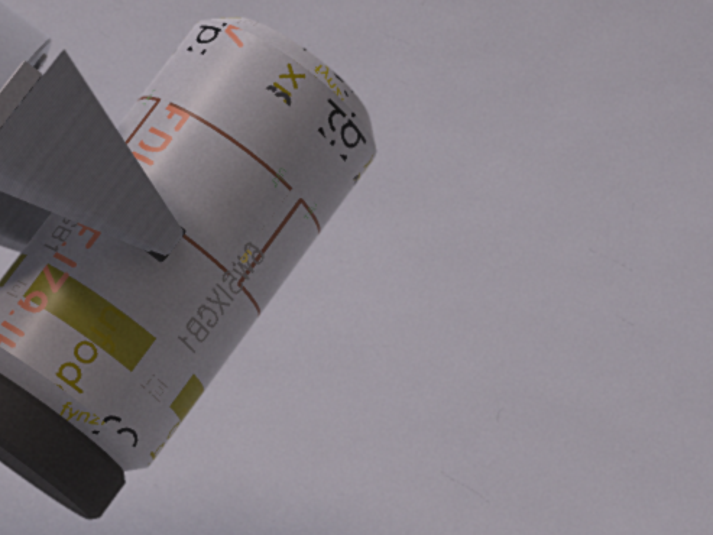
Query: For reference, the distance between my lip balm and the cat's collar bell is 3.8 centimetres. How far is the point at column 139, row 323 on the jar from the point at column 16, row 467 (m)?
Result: Straight line: 0.056 m.
